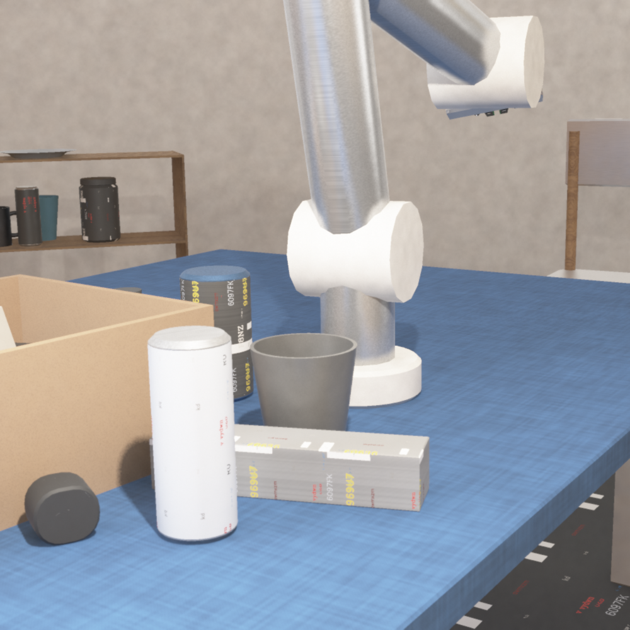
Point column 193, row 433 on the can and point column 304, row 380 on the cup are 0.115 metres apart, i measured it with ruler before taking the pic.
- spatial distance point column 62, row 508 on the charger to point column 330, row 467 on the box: 0.143 metres.
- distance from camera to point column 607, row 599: 1.505 metres.
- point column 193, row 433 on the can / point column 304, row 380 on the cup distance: 0.115 metres.
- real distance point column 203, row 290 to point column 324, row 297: 0.089 metres.
